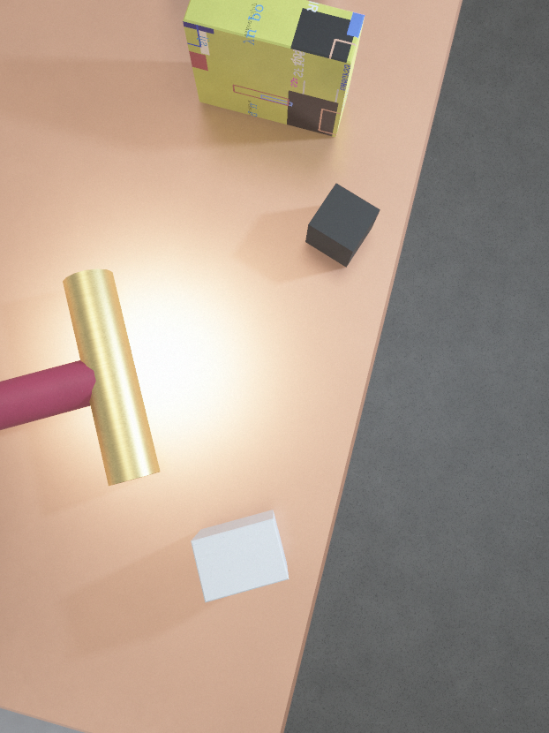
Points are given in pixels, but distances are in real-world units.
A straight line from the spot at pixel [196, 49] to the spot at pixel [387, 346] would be 98 cm long.
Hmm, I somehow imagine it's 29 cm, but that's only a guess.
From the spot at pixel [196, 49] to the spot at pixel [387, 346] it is 98 cm.
